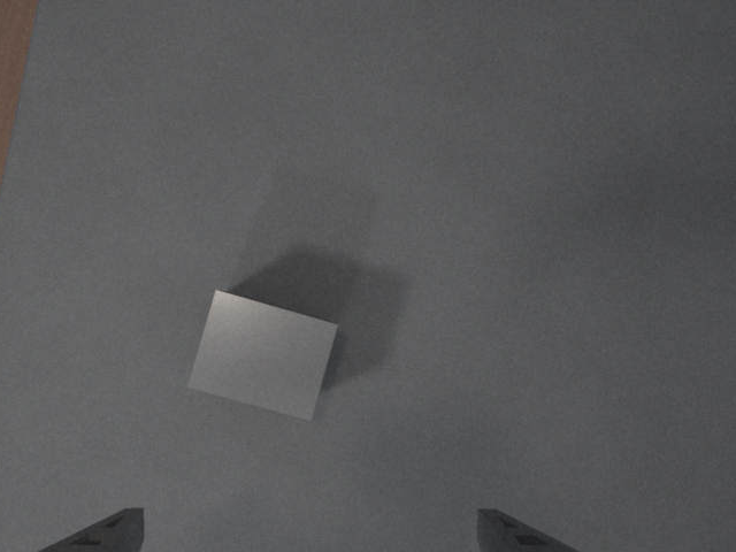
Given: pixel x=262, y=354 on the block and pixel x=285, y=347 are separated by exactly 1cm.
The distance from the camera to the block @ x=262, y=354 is 27.1cm.
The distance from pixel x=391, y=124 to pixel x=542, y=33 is 9.6cm.
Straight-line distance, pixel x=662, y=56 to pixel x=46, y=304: 34.9cm.
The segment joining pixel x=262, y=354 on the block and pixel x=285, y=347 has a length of 1cm.
